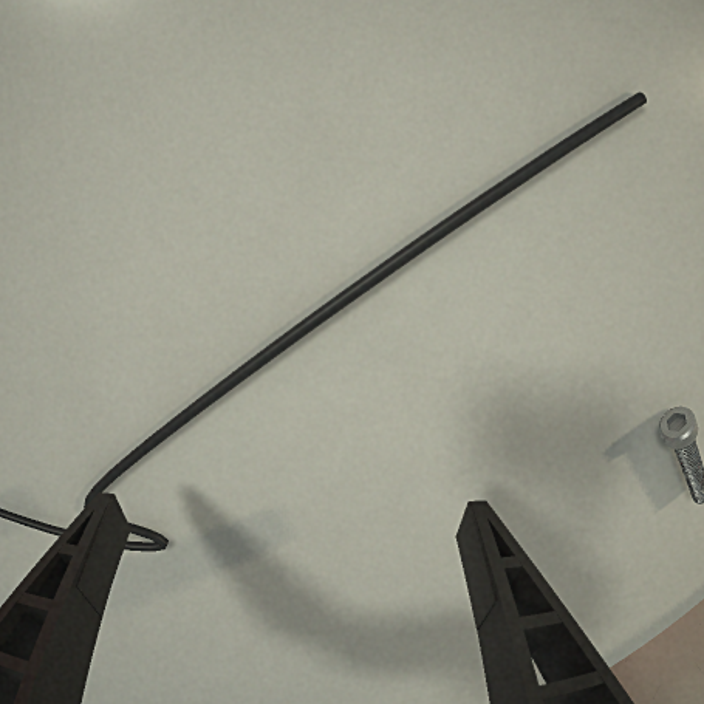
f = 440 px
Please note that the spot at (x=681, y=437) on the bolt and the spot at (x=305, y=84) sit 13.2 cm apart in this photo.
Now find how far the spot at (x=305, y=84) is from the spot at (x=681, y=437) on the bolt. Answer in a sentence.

Measured in 3D, the distance from the spot at (x=681, y=437) on the bolt to the spot at (x=305, y=84) is 13.2 cm.

